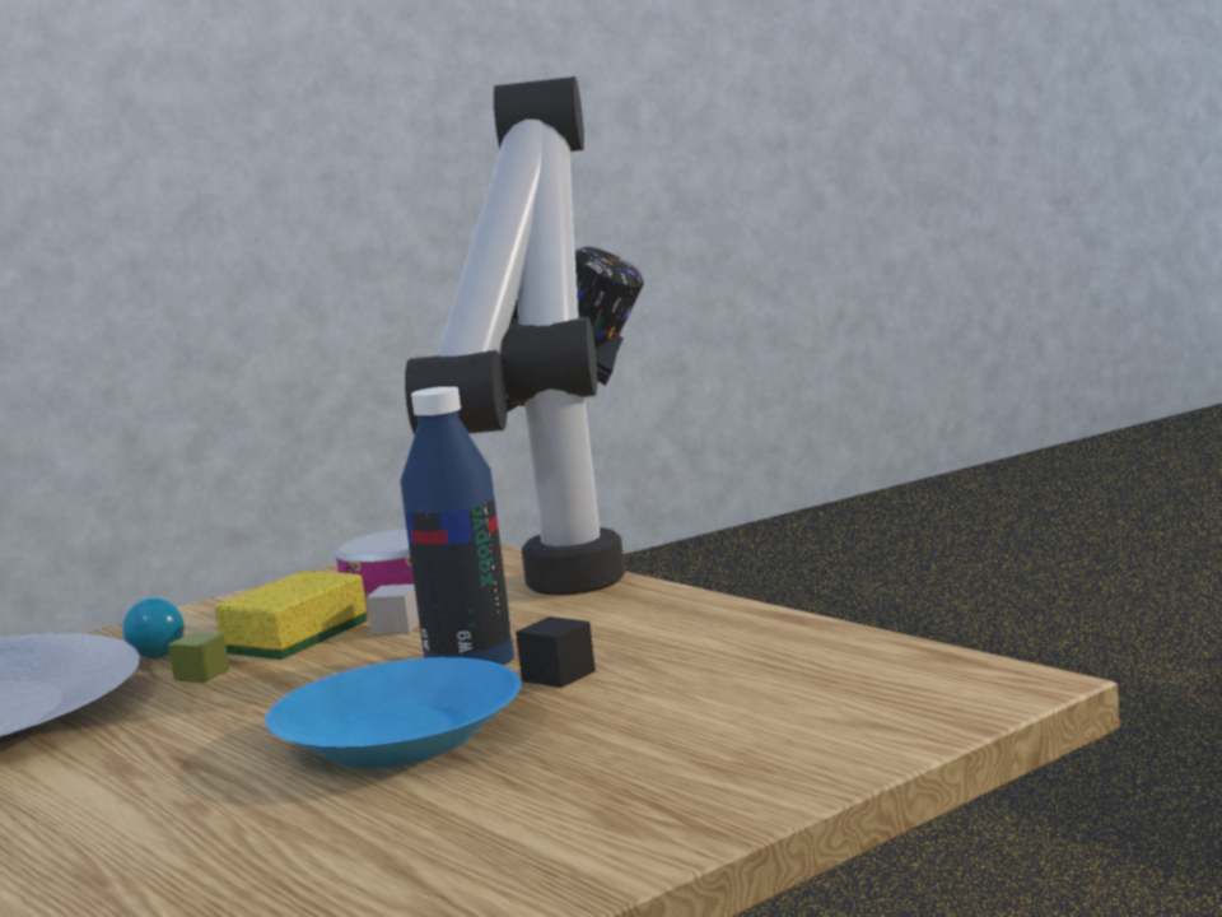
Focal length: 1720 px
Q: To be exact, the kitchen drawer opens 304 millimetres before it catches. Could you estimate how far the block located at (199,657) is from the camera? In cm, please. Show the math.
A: Actual span ~ 3.7 cm
Opposite edges: (170, 661), (226, 653)
Span in pixels = sqrt((226 - 170)**2 + (661 - 653)**2) = 57 px
Distance = focal length * actual span / span in pixels = 1720 * 3.7 / 57 = 111.6 cm
